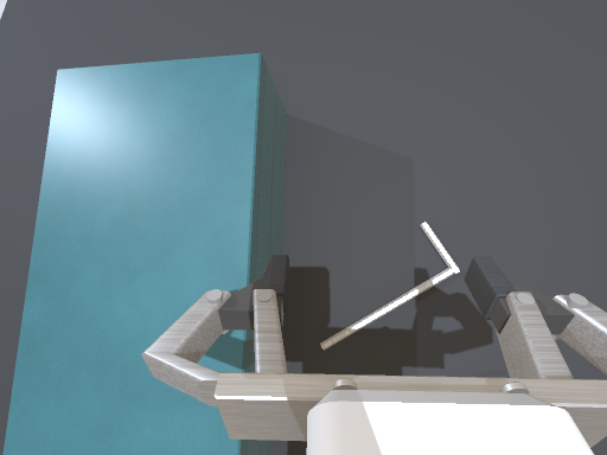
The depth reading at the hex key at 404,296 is 17.1 centimetres.
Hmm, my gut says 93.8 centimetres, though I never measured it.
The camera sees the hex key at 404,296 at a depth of 17.1 centimetres.
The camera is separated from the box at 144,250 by 13.8 centimetres.
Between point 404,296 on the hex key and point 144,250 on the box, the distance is 13.2 centimetres.
